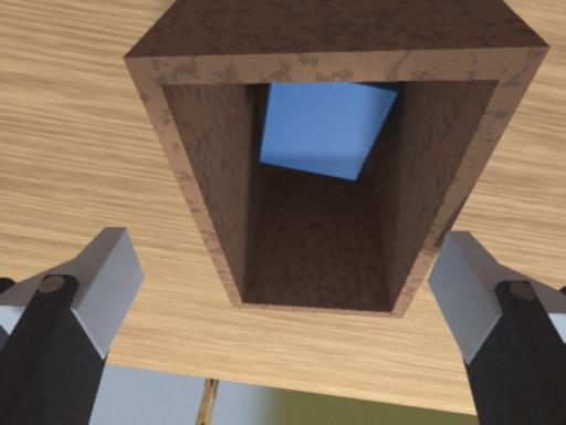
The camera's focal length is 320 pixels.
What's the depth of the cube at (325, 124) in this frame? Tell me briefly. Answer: The cube at (325, 124) is at a depth of 11.7cm.
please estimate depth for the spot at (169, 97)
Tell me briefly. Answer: The z-distance from the camera to the spot at (169, 97) is 6.8cm.
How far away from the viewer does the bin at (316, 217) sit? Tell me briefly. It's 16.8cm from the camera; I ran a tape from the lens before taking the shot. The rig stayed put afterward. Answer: The camera is separated from the bin at (316, 217) by 16.8cm.
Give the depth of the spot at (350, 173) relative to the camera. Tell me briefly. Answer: The z-distance from the camera to the spot at (350, 173) is 13.3cm.
